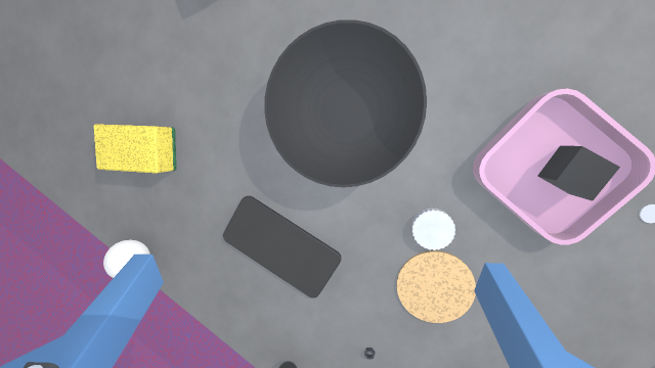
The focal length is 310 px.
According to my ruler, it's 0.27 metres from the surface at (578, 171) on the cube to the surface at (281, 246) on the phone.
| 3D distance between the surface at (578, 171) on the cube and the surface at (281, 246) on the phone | 0.27 metres. |
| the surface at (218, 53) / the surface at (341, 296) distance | 0.284 metres. |
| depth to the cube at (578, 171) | 0.242 metres. |
